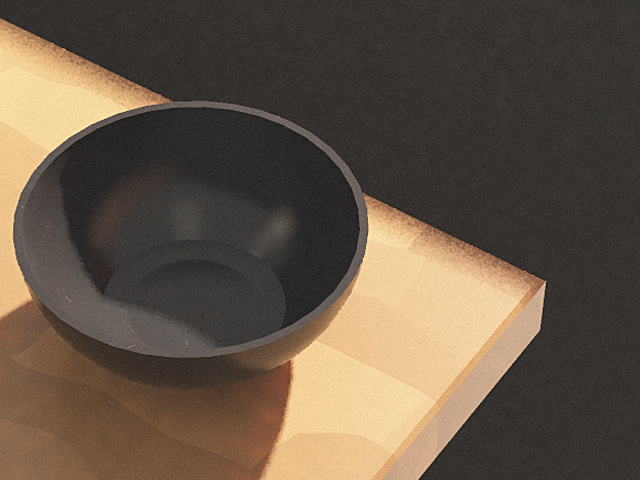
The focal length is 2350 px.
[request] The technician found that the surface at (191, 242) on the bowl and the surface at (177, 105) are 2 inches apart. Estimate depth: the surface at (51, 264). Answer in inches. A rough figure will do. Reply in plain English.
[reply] In camera coordinates, the surface at (51, 264) has a depth of 32 inches.
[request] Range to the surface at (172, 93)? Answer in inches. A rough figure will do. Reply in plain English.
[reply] The surface at (172, 93) sits 46 inches from the camera.
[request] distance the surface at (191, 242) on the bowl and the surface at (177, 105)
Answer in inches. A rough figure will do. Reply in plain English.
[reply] Measured point to point, the surface at (191, 242) on the bowl and the surface at (177, 105) are 2 inches apart.
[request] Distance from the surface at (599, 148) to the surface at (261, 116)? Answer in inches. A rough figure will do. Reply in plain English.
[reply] A string stretched from the surface at (261, 116) to the surface at (599, 148) would measure 9 inches.
